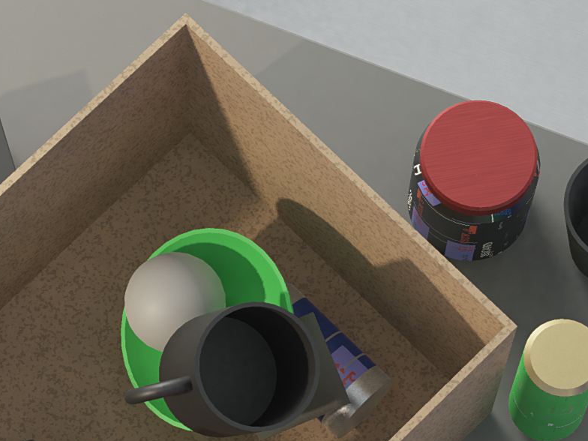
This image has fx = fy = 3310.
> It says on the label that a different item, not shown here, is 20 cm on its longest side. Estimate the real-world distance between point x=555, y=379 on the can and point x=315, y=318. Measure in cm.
approx. 18 cm
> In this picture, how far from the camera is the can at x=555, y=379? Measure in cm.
approx. 218 cm
